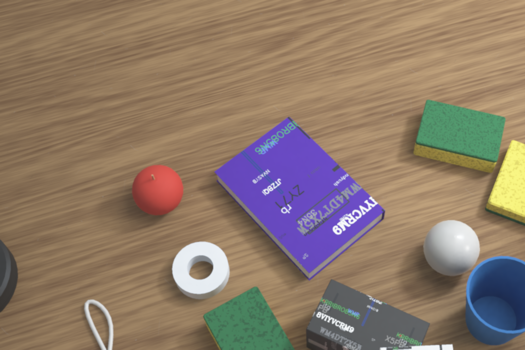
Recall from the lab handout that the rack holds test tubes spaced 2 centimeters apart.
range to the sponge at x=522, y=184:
104.9 centimeters
